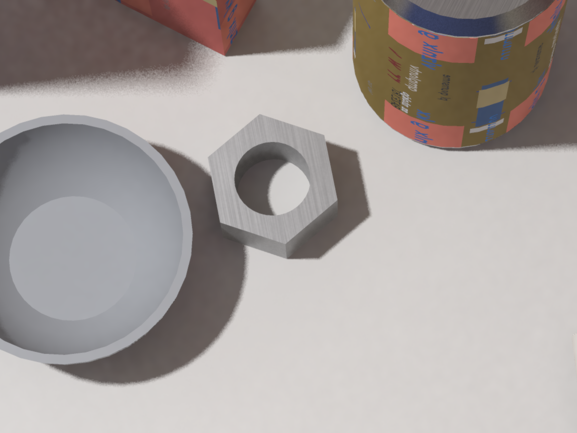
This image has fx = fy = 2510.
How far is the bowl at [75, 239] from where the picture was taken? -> 0.825 m
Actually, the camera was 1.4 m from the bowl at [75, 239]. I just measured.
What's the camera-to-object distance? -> 1.4 m
